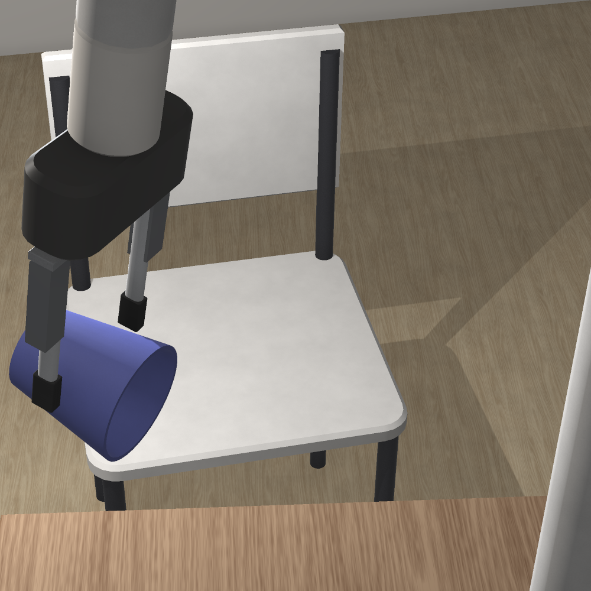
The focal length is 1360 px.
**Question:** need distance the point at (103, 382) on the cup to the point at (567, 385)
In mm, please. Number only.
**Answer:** 1883

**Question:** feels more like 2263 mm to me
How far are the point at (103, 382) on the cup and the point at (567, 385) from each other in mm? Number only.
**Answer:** 1883

